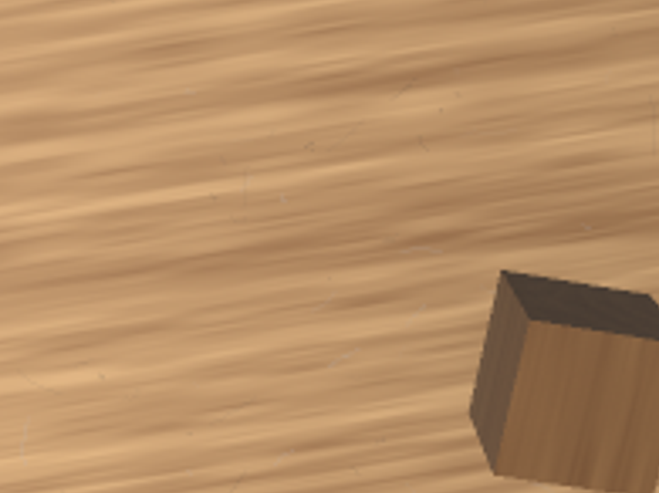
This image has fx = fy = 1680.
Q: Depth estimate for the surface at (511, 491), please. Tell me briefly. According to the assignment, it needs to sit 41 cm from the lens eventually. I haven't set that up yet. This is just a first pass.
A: The z-distance from the camera to the surface at (511, 491) is 41.1 cm.
